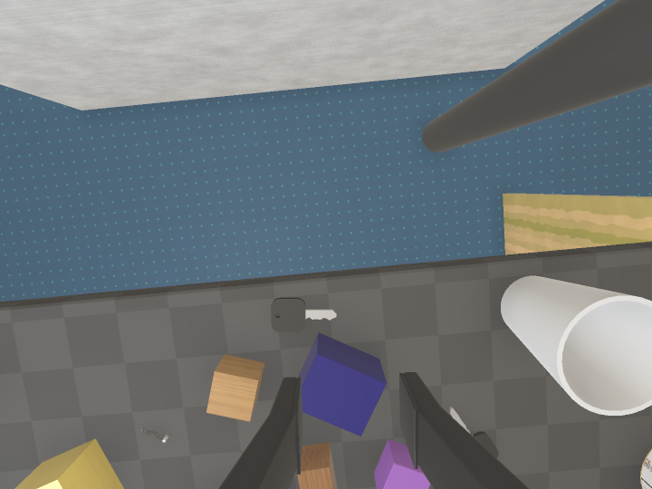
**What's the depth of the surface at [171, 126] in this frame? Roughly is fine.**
roughly 119 cm

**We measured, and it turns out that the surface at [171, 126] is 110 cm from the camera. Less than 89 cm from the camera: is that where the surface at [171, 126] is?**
no

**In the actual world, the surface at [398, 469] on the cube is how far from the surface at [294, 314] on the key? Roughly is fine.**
roughly 13 cm

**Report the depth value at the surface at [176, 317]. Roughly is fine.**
roughly 32 cm

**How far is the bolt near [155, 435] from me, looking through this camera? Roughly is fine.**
roughly 33 cm

